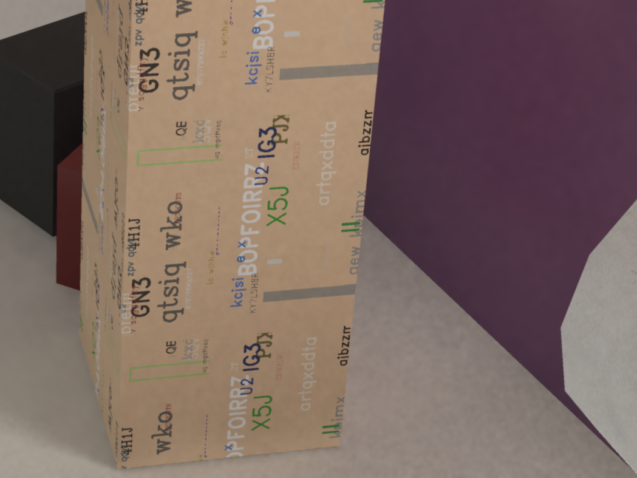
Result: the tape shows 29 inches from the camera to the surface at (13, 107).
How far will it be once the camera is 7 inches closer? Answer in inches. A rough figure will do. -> It works out to 22 inches.
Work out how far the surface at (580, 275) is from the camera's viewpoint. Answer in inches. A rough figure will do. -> The range from the camera to the surface at (580, 275) is 26 inches.
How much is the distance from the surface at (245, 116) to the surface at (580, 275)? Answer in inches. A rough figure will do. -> The Euclidean distance from the surface at (245, 116) to the surface at (580, 275) measures 5 inches.
